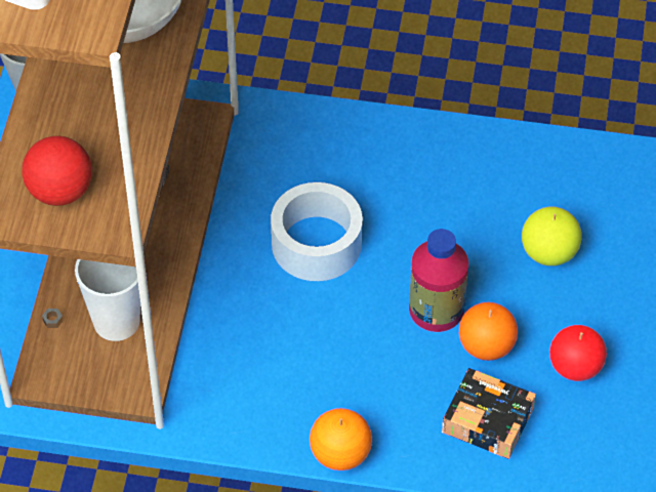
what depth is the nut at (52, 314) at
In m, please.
It's 2.35 metres away.
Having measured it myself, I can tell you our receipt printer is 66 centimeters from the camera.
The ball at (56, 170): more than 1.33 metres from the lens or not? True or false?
True
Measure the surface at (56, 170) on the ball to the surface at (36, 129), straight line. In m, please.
approx 0.12 metres
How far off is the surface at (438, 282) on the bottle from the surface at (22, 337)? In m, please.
0.46 metres or so.
